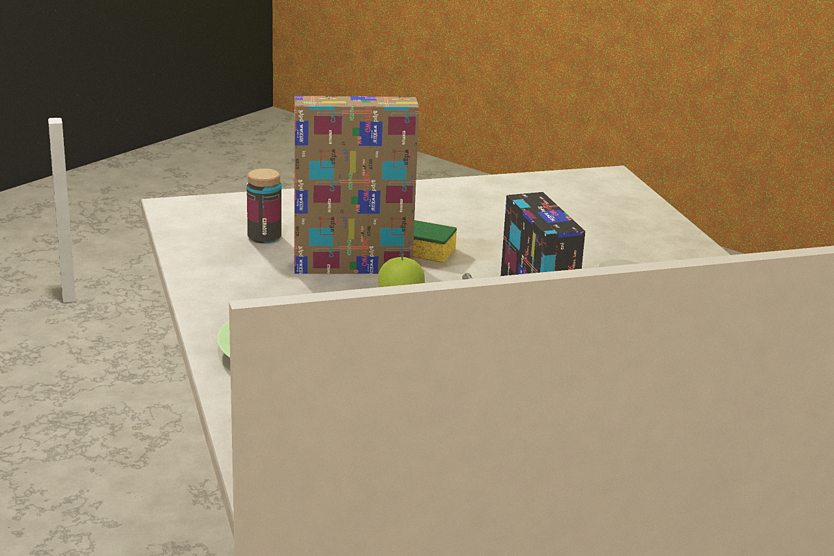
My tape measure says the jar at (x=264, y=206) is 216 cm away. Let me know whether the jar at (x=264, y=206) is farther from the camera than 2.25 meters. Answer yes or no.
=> No.
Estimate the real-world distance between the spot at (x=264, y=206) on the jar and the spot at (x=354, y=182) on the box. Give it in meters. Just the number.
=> 0.2
